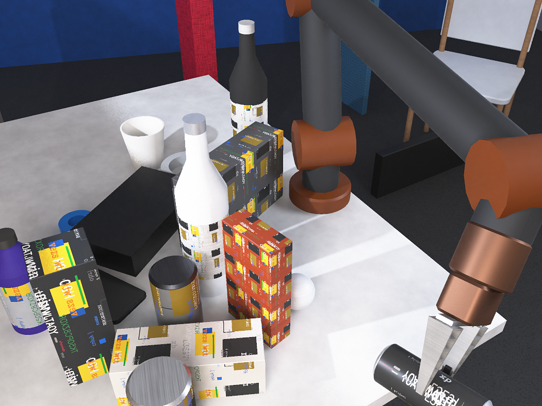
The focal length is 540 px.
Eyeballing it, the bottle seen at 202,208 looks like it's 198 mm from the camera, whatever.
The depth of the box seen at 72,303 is 662 mm.
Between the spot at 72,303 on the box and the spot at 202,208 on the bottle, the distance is 207 mm.
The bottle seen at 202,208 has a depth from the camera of 759 mm.
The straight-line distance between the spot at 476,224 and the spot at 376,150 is 2253 mm.
